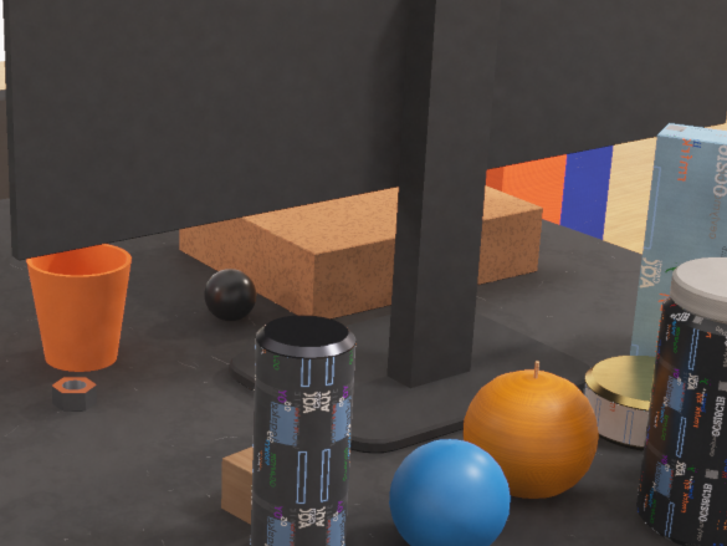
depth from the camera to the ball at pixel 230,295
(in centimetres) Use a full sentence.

The depth of the ball at pixel 230,295 is 117.3 centimetres.

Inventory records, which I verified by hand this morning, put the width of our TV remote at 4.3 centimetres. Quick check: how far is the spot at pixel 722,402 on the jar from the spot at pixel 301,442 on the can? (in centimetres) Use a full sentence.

The distance from the spot at pixel 722,402 on the jar to the spot at pixel 301,442 on the can is 23.2 centimetres.

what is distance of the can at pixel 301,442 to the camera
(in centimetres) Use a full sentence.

The can at pixel 301,442 has a depth from the camera of 82.2 centimetres.

